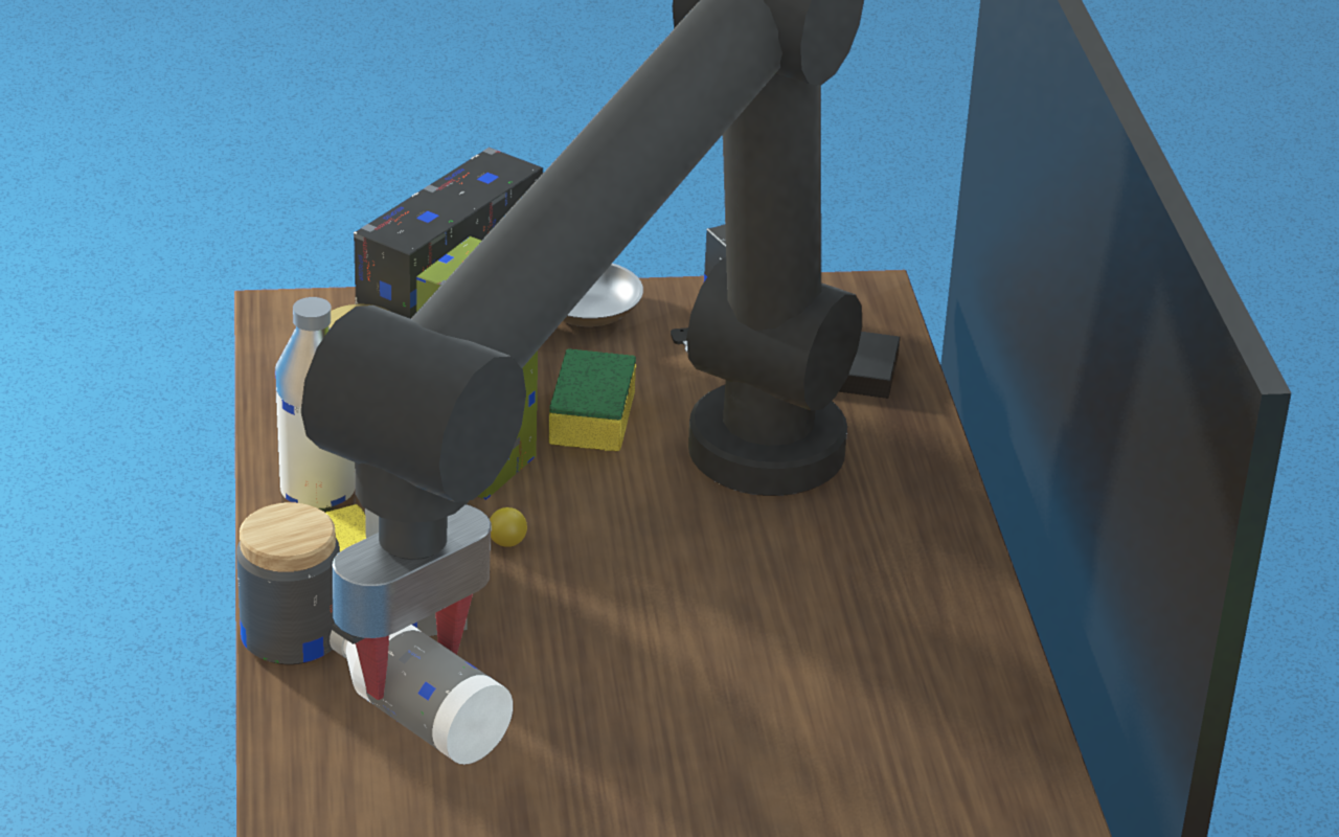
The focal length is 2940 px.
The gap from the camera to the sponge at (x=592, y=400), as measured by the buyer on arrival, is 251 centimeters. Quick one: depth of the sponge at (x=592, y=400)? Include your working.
Distance from the camera = 251.0 cm, as given
Answer: 251.0 cm
